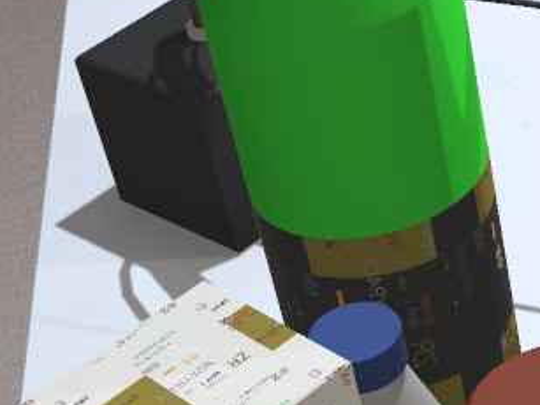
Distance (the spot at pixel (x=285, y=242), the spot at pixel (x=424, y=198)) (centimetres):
5.3
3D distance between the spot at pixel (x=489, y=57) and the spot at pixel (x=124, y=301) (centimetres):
27.3
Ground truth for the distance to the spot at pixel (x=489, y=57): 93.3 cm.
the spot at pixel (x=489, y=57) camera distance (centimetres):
93.3
